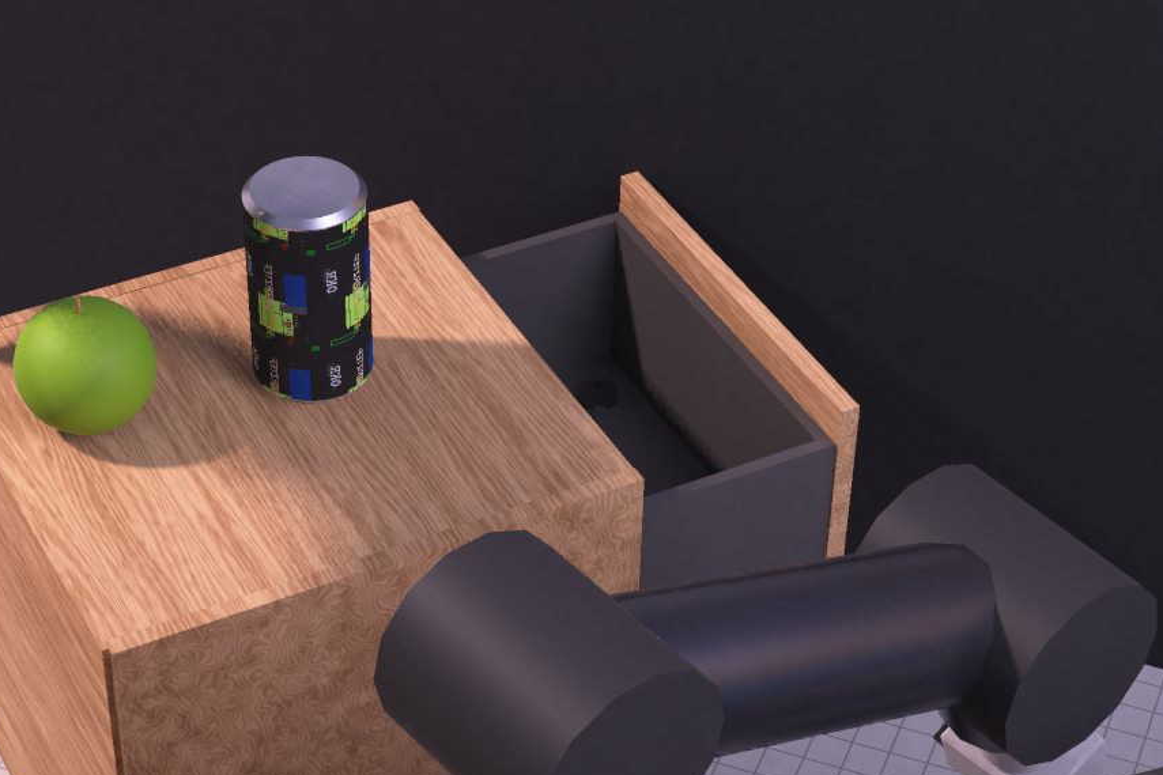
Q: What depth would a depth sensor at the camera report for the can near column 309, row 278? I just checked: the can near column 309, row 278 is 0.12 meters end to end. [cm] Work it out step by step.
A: True size = 12.0 cm (from the question)
Edge pixels: (303, 156), (311, 402)
Size in pixels = sqrt((311 - 303)^2 + (402 - 156)^2) = 246 px
Focal length: about 2910 px
Depth = focal length * true size / size in pixels = 2910 * 12.0 / 246 = 142.0 cm
